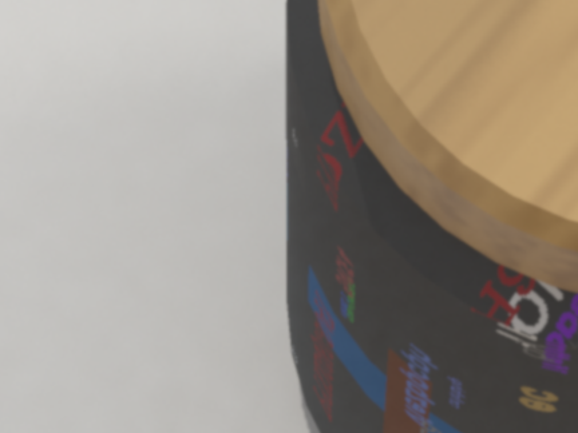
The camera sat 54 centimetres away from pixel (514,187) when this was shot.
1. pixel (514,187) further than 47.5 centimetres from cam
yes
